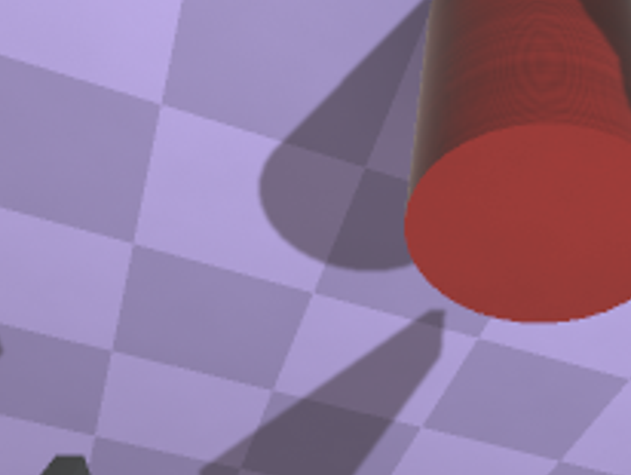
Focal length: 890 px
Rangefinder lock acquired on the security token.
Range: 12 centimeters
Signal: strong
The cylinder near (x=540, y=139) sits 14 centimeters from the camera.
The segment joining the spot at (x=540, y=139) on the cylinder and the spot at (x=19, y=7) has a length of 13.8 centimeters.
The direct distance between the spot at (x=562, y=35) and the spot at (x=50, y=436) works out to 26.7 centimeters.
